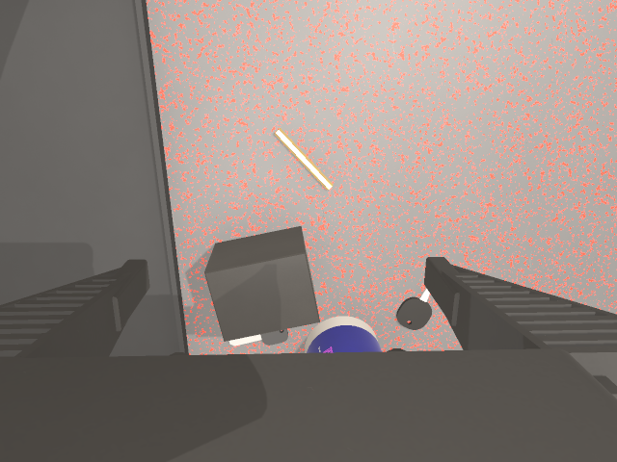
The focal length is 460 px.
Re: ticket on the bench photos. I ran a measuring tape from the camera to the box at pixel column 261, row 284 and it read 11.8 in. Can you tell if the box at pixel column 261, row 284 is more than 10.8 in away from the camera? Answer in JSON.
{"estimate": true}
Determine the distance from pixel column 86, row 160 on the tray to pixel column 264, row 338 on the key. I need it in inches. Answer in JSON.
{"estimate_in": 7.4}
